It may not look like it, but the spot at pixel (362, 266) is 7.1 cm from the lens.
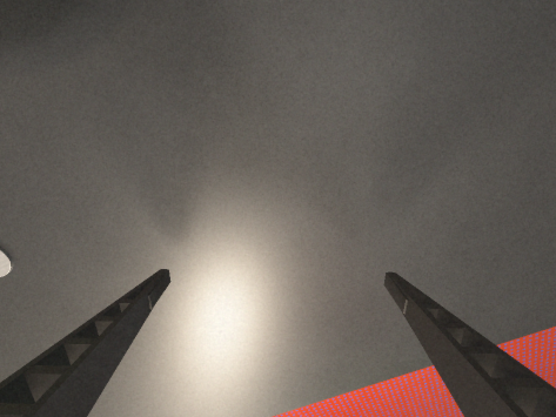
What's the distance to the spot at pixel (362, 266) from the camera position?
7.1 cm
